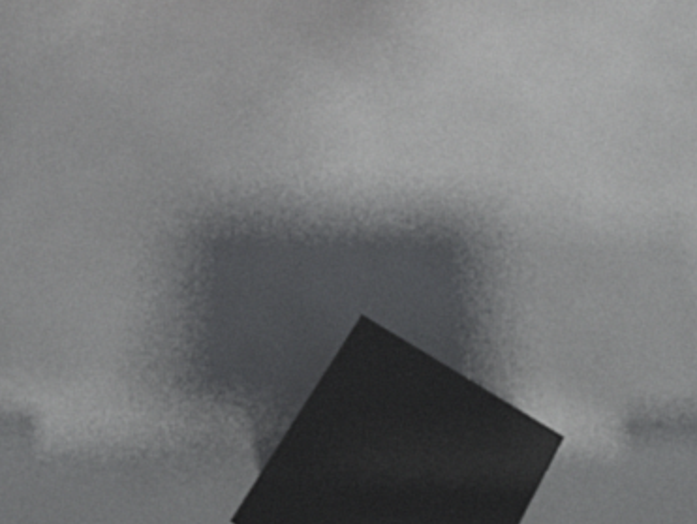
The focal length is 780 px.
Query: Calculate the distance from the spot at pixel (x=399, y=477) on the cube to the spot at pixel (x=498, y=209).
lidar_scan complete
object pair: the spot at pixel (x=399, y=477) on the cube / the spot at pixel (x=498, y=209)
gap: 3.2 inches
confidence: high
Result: 3.2 inches
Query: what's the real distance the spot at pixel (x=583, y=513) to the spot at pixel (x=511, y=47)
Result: 4.7 inches
